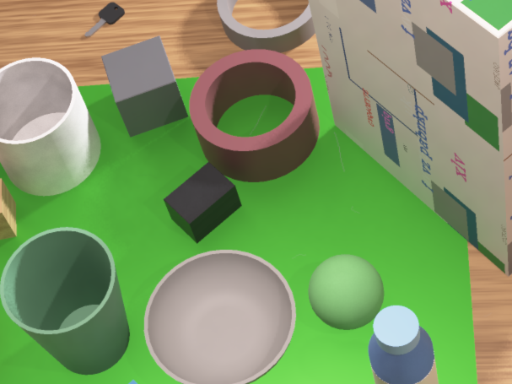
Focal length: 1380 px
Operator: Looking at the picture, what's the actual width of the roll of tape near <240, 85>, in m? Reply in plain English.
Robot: The width of the roll of tape near <240, 85> is 0.1 m.
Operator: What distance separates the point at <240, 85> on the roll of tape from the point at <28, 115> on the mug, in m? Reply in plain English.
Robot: Taking depth into account, the point at <240, 85> on the roll of tape and the point at <28, 115> on the mug are 0.193 m apart.
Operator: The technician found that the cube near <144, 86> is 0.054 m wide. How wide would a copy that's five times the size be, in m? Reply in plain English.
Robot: That would be 0.27 m.
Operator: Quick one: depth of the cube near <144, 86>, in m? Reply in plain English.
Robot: The depth of the cube near <144, 86> is 1.182 m.
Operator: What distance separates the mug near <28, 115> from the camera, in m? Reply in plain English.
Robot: The range from the camera to the mug near <28, 115> is 1.247 m.
